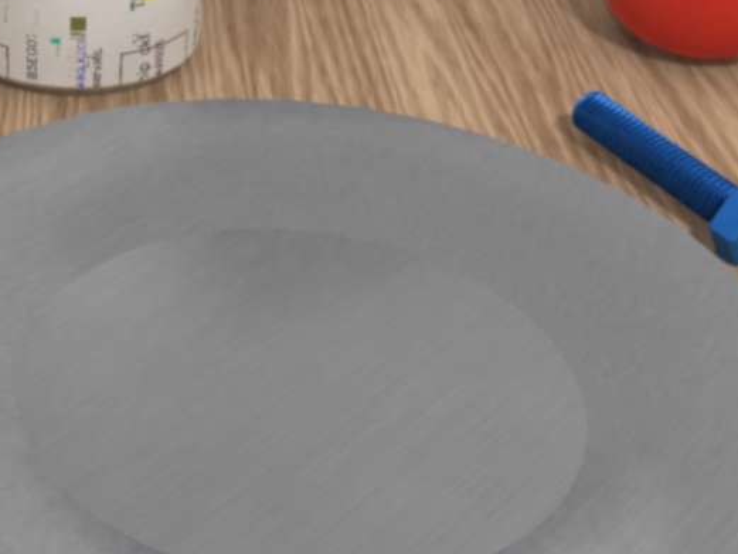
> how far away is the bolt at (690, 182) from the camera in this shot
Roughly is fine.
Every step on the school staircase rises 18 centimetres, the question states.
43 centimetres.
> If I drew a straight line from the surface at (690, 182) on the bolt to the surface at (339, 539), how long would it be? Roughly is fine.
16 centimetres.
